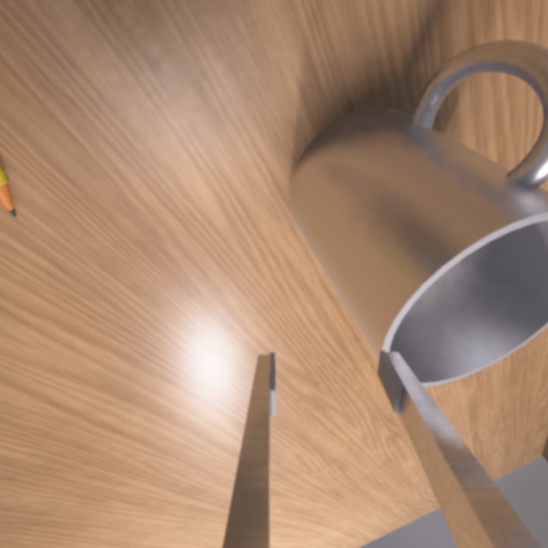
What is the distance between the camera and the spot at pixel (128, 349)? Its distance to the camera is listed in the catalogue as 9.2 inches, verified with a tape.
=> 9.2 inches.
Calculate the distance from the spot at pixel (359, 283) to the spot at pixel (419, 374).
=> 2.2 inches.
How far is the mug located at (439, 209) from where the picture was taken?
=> 4.4 inches.
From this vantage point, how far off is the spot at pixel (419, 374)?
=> 6 inches.
